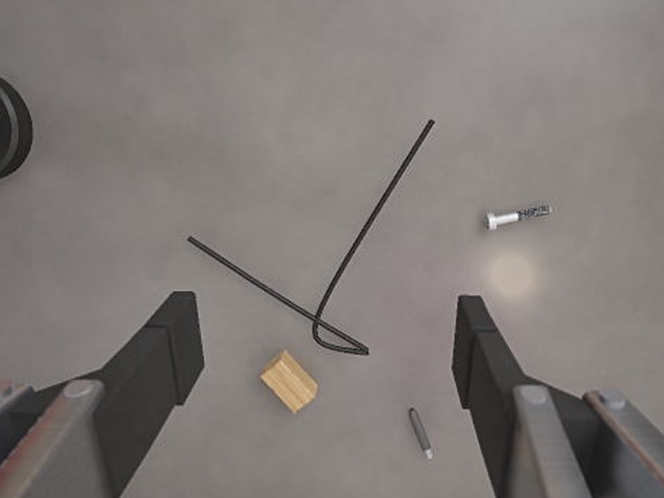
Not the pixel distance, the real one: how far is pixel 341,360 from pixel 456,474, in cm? 15.9 cm
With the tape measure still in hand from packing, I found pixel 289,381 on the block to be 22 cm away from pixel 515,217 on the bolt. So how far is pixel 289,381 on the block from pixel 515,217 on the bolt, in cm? 22 cm
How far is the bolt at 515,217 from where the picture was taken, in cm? 36.1 cm
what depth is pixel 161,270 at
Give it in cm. 40.1 cm
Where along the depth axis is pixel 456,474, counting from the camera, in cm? 41.9 cm
